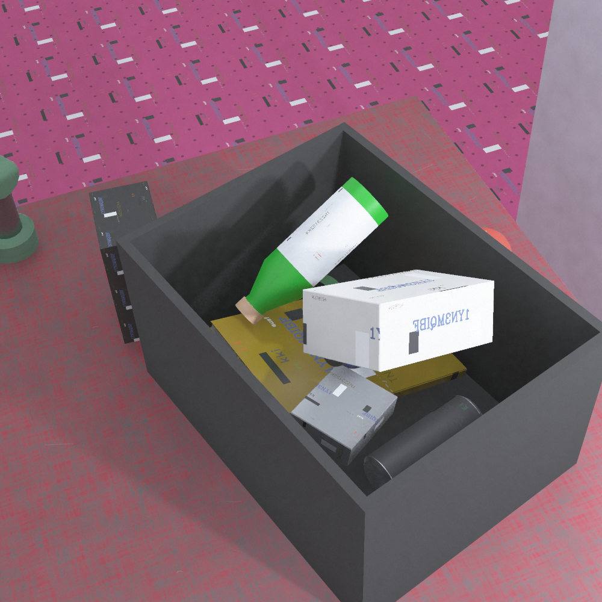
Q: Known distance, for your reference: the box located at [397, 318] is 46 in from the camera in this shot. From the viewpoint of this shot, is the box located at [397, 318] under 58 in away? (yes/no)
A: Yes
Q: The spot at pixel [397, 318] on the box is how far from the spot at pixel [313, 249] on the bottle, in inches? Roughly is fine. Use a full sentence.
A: A string stretched from the spot at pixel [313, 249] on the bottle to the spot at pixel [397, 318] on the box would measure 10 in.
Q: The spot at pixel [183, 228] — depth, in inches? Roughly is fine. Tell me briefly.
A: The depth of the spot at pixel [183, 228] is 56 in.
